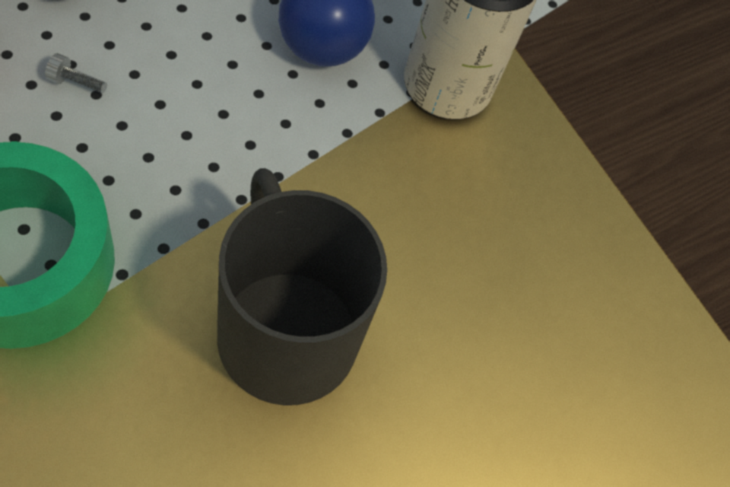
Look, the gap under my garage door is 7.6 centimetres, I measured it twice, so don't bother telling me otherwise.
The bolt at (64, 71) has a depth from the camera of 60.9 centimetres.
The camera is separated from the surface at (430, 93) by 63.1 centimetres.
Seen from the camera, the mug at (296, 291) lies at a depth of 57.1 centimetres.
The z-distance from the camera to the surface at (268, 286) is 57 centimetres.
